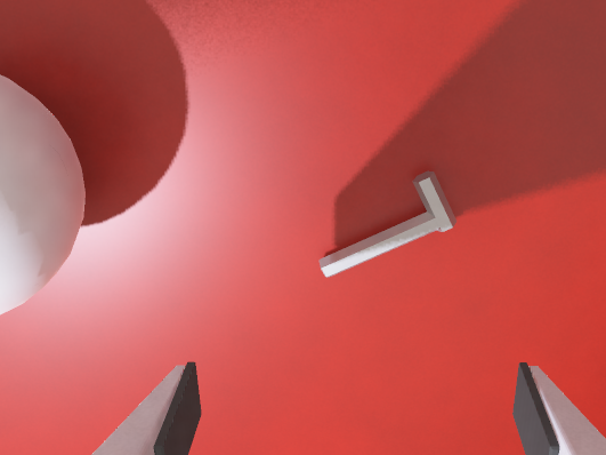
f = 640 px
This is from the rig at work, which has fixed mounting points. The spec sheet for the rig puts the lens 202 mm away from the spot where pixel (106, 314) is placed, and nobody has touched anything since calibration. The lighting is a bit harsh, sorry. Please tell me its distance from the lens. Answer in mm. 202 mm
